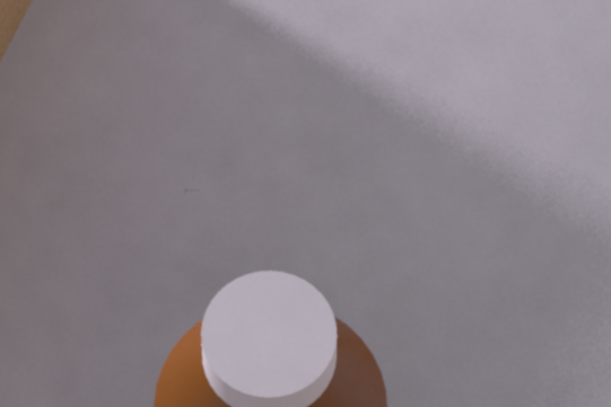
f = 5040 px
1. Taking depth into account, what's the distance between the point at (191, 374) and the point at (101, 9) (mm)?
199
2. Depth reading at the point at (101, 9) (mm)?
1314
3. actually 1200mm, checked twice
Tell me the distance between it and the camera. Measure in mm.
1200
